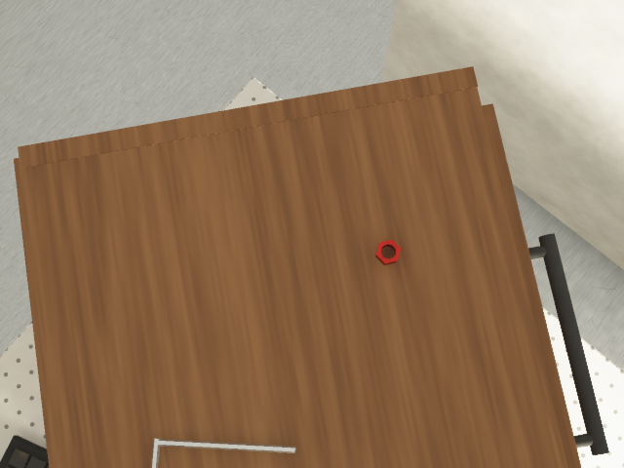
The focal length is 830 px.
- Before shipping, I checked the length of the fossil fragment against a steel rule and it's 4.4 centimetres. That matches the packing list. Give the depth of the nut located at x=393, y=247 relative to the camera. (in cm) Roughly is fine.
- 48 centimetres
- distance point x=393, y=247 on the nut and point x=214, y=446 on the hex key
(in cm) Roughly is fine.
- 15 centimetres
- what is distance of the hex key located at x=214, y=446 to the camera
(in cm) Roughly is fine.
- 46 centimetres
